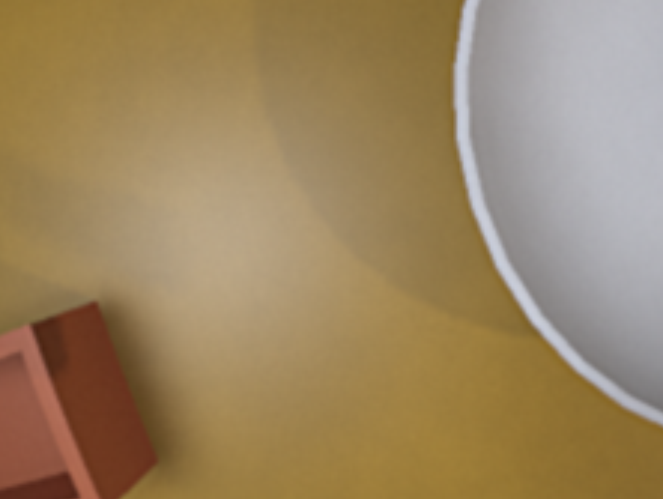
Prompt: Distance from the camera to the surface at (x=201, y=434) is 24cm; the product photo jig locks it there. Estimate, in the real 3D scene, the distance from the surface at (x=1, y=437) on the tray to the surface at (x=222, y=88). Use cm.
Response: 14.6 cm.

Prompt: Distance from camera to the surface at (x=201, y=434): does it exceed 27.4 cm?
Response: No.

